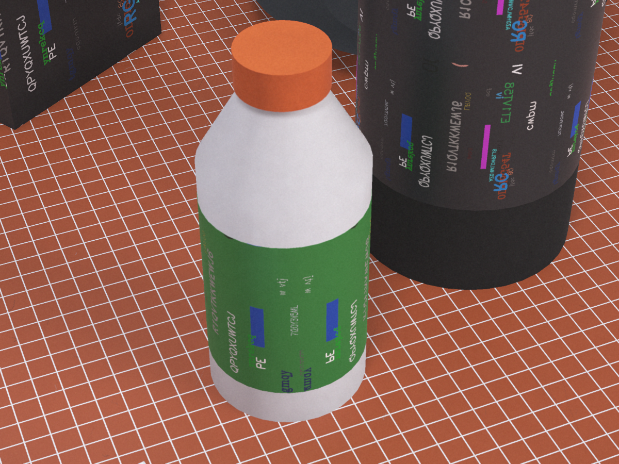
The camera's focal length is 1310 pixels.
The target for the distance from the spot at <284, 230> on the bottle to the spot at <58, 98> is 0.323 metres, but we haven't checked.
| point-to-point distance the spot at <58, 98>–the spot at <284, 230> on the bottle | 0.237 metres |
